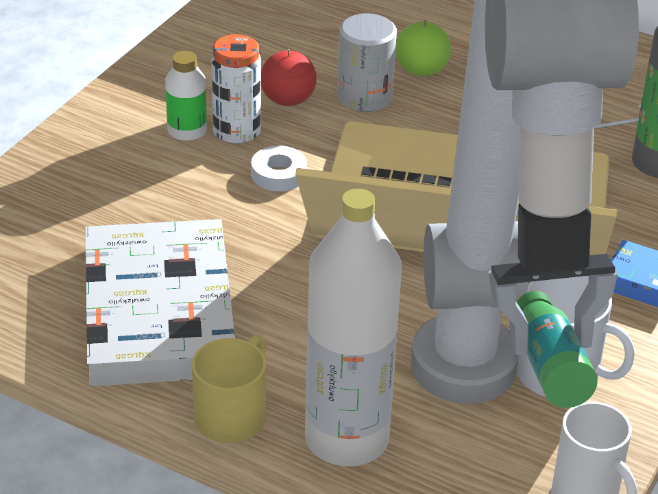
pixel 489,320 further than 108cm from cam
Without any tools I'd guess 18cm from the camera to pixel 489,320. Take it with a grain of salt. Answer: yes
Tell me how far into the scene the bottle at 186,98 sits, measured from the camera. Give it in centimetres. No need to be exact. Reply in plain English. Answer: Somewhere near 204cm.
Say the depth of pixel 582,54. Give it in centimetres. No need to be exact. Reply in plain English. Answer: Around 116cm.
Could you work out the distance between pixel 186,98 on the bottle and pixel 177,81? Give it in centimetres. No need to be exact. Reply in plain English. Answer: 2cm or so.
